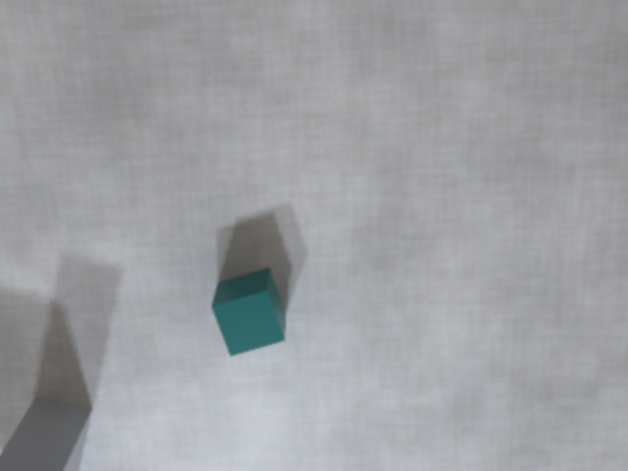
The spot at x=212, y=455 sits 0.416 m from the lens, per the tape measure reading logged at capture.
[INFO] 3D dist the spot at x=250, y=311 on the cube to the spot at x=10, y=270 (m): 0.126
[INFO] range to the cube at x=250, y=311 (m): 0.354
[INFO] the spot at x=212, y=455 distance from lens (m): 0.416
